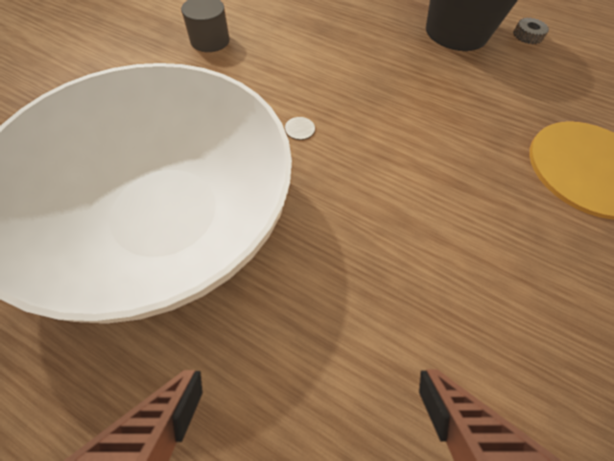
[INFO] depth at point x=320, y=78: 303 mm
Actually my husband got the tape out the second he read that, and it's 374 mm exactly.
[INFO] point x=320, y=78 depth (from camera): 374 mm
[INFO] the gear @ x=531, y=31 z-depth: 410 mm
